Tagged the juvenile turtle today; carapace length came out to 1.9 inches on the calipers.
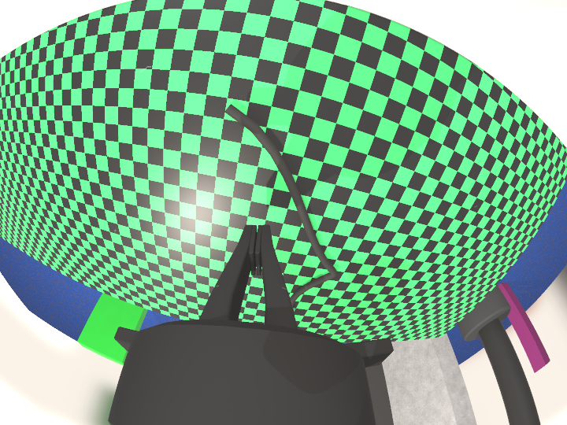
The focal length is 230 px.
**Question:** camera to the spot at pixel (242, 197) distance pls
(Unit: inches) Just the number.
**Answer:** 5.3

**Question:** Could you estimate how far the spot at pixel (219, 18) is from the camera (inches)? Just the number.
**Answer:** 3.1

